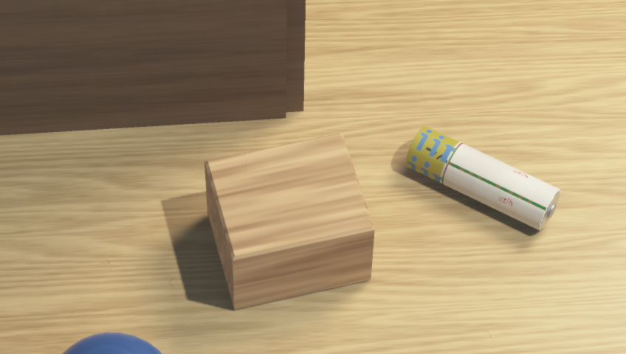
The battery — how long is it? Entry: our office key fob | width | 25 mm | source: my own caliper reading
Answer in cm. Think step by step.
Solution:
Depth ~ 86.2 cm
Edge pixels: (412, 143), (554, 211)
Size in the image = sqrt((554 - 412)**2 + (211 - 143)**2) = 157 px
Focal length ~ 1890 px
True size = depth * size in the image / focal length = 86.2 * 157 / 1890 = 7.2 cm
